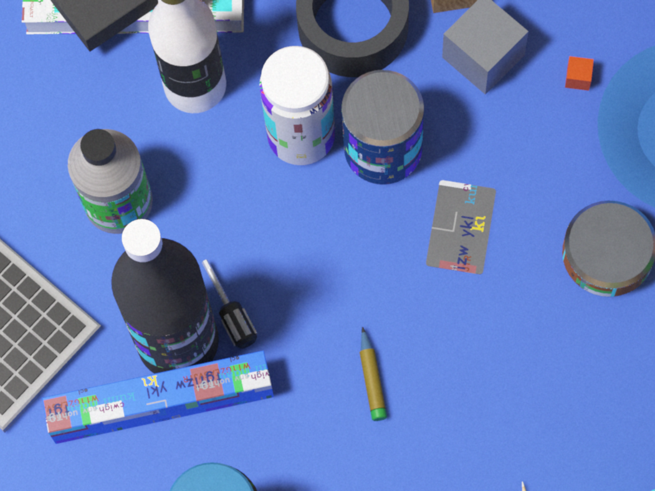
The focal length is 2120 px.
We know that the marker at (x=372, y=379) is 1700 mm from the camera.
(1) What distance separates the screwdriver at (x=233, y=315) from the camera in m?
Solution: 1.71
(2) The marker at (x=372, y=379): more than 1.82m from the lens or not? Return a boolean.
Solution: False
